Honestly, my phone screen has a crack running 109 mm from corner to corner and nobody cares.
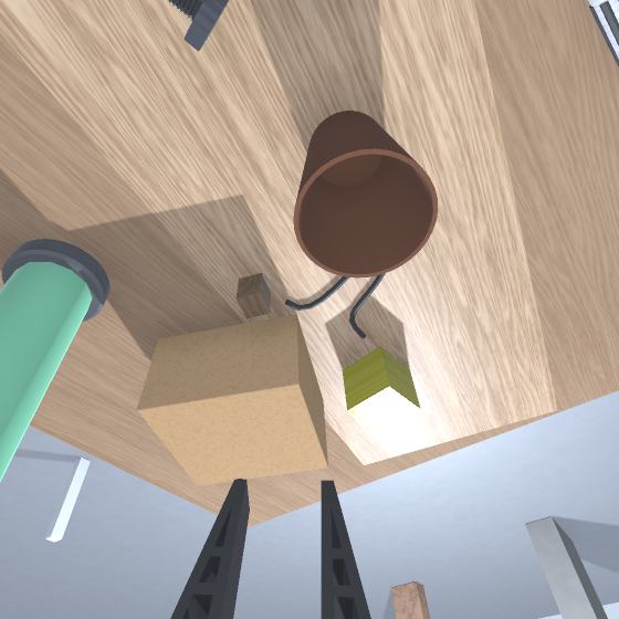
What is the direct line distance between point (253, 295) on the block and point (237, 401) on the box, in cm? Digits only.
10.2
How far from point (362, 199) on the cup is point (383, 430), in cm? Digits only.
38.2
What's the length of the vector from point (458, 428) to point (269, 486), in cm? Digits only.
32
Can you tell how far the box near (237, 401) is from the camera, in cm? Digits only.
41.4
